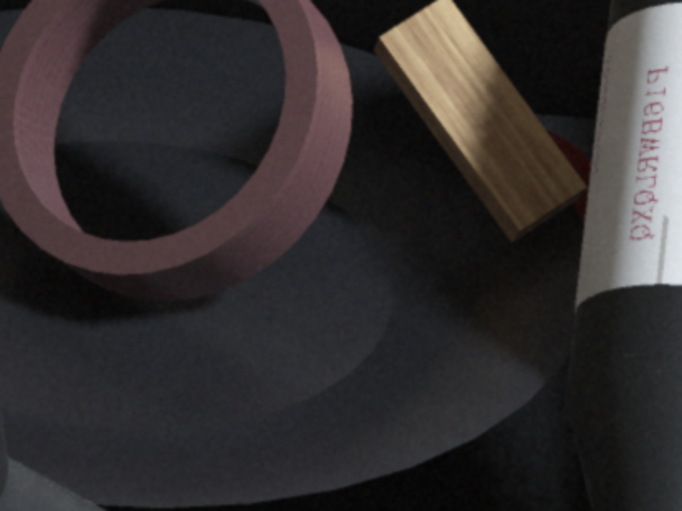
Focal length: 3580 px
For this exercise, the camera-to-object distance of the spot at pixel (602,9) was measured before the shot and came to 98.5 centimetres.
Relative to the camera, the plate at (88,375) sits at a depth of 85.7 centimetres.
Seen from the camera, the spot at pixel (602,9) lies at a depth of 98.5 centimetres.
